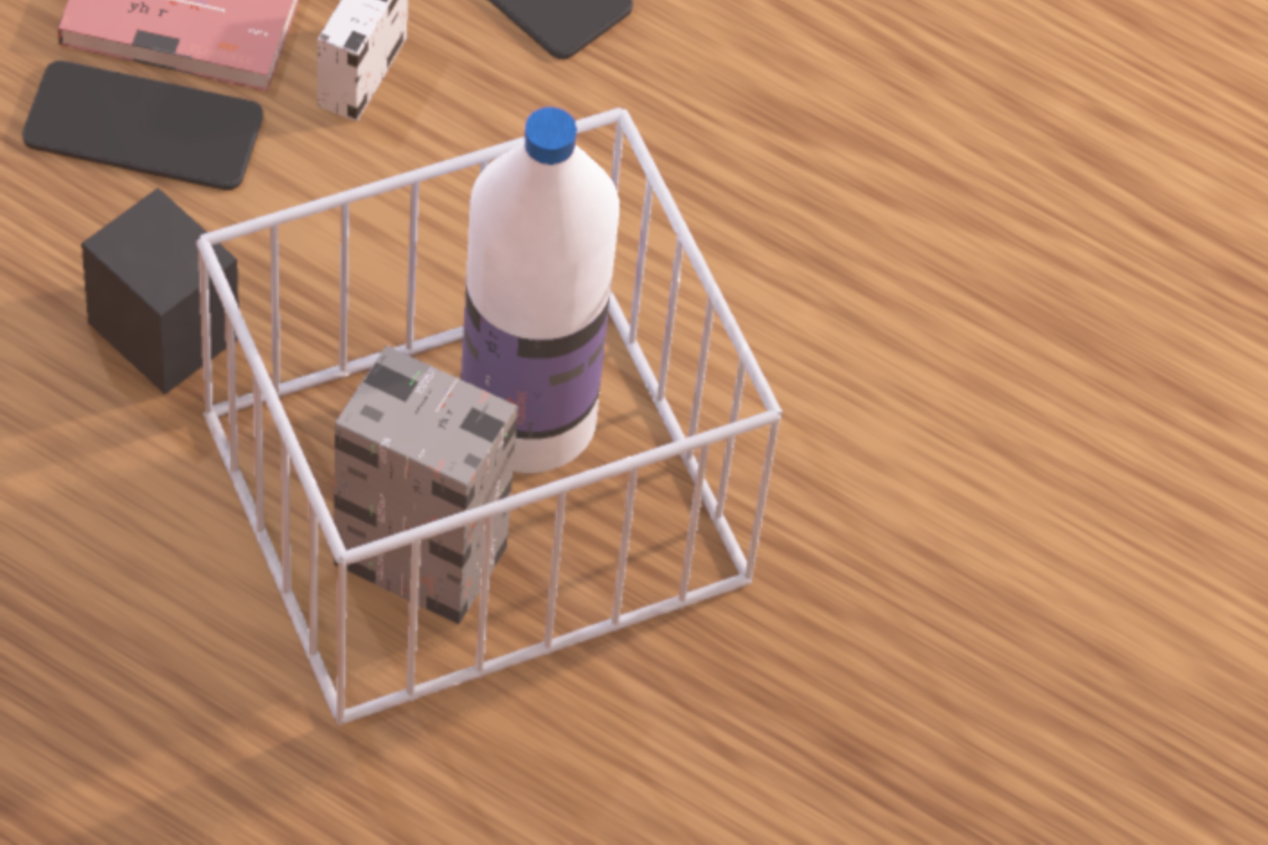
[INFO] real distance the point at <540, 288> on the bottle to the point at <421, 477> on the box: 0.13 m.
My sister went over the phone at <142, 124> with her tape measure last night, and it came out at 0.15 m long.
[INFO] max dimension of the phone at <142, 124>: 0.15 m.
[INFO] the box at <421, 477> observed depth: 2.46 m.
